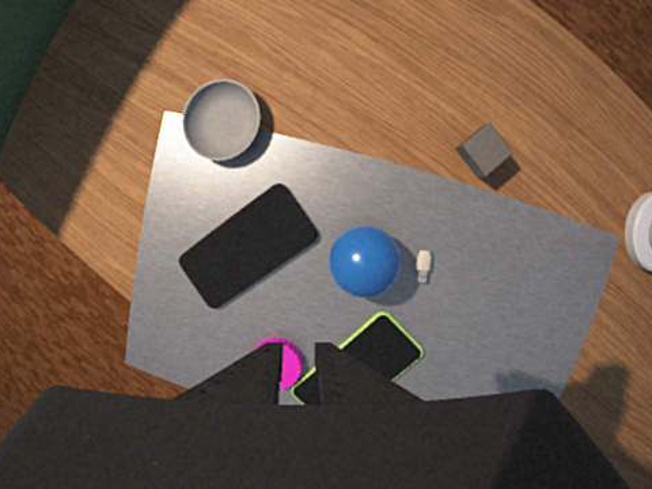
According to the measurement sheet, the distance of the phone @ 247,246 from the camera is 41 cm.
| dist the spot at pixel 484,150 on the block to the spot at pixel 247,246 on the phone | 24.7 cm |
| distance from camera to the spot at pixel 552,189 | 37.9 cm |
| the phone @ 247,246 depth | 41 cm |
